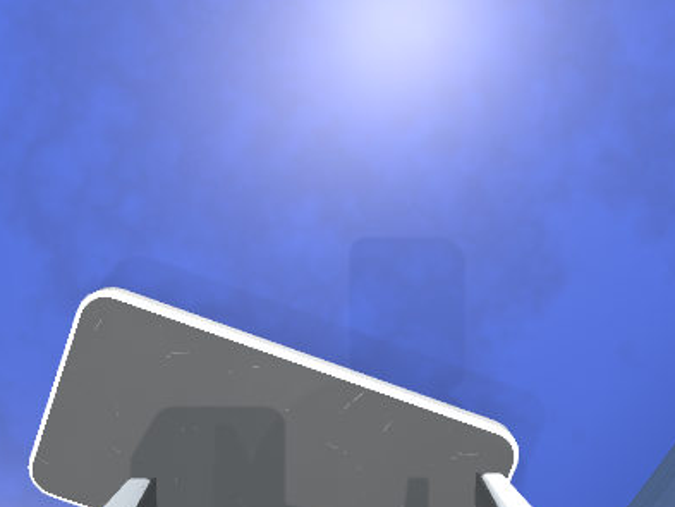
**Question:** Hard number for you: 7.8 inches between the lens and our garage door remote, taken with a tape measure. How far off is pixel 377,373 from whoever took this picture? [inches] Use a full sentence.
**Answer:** Seen from the camera, pixel 377,373 lies at a depth of 7.8 inches.

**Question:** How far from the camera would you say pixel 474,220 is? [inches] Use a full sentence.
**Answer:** The scene depth at pixel 474,220 is 7.5 inches.

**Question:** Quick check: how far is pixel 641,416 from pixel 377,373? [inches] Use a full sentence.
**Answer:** Pixel 641,416 and pixel 377,373 are 3.7 inches apart.

